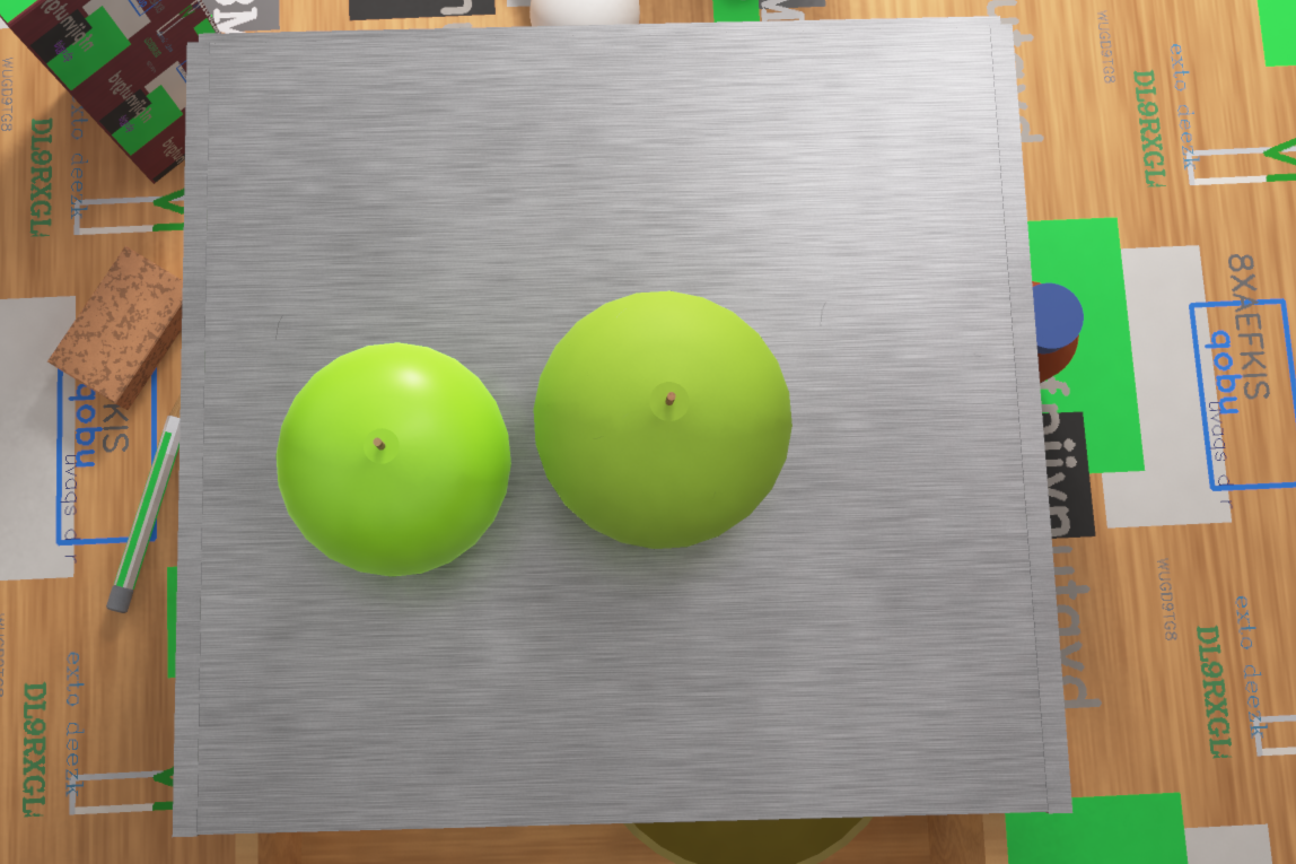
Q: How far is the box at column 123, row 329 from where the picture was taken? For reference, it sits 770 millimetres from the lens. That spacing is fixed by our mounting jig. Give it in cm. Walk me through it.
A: Depth ≈ 77.0 cm, as given
So the depth is 77.0 cm.
